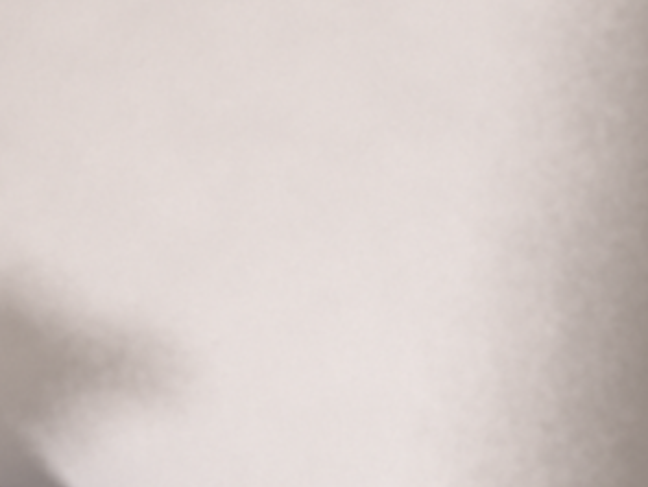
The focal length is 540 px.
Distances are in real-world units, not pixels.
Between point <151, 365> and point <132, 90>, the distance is 0.163 metres.
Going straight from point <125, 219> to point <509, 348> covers 0.194 metres.
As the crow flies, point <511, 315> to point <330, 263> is 0.084 metres.
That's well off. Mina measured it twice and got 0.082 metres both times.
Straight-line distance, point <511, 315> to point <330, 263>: 0.082 metres.
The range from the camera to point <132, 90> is 0.304 metres.
